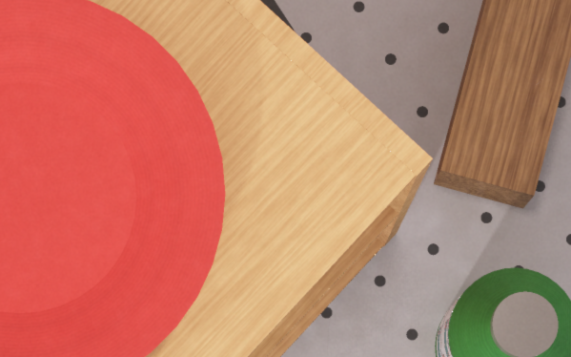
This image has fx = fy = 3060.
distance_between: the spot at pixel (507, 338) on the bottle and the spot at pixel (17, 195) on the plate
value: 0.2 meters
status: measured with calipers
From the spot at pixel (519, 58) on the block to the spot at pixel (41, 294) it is 0.3 meters.
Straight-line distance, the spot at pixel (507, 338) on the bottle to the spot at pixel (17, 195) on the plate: 0.2 meters.
